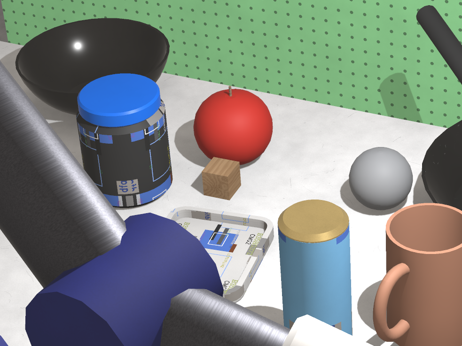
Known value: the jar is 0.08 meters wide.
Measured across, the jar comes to 0.08 meters.
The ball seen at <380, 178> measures 0.06 meters across.
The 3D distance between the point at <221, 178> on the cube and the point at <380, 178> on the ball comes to 0.15 meters.
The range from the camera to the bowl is 1.55 meters.
